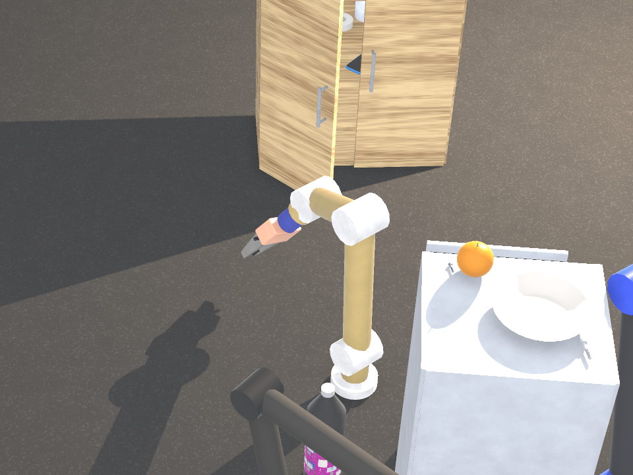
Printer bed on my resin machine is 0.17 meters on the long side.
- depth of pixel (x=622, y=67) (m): 4.4
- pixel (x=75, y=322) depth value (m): 3.4
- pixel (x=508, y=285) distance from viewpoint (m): 2.5
